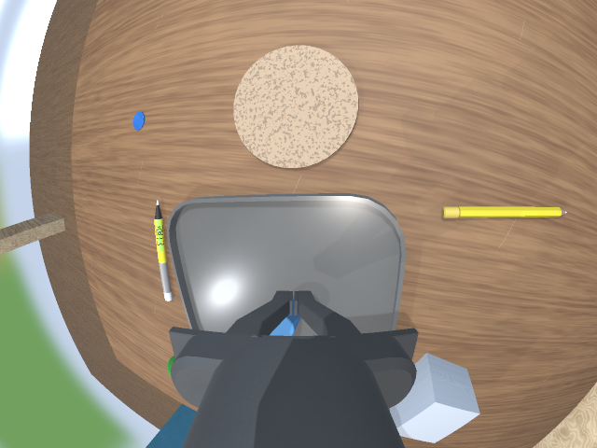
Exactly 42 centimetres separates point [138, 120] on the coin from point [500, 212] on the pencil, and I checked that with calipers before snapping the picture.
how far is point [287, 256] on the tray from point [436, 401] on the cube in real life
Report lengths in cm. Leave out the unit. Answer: 21.1
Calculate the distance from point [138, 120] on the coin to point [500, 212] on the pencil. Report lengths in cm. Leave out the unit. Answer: 42
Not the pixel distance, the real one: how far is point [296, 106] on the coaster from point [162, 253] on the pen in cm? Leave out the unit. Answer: 24.2
